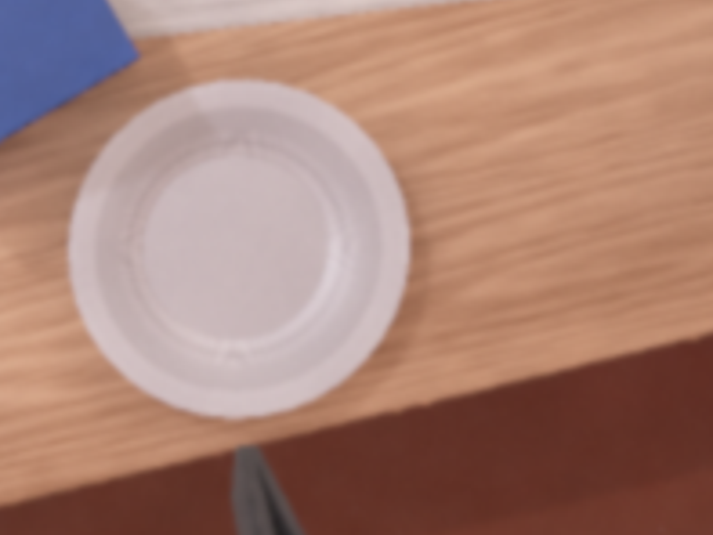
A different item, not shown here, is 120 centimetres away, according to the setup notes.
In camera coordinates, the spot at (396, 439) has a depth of 75.4 centimetres.
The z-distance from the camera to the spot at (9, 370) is 40.7 centimetres.
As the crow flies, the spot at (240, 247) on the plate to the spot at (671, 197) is 20.2 centimetres.
